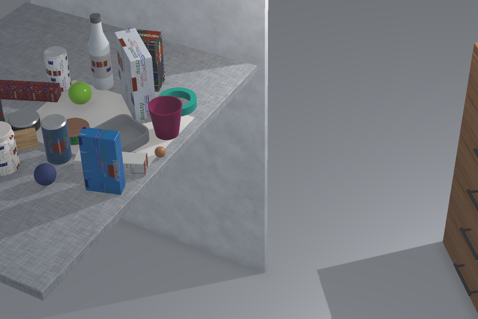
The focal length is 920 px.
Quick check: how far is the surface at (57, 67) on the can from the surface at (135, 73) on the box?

The distance is about 0.3 m.

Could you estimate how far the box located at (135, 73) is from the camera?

Estimated at 2.44 m.

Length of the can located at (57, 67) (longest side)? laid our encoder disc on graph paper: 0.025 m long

Somewhere around 0.12 m.

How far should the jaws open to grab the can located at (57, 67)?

Somewhere near 0.07 m.

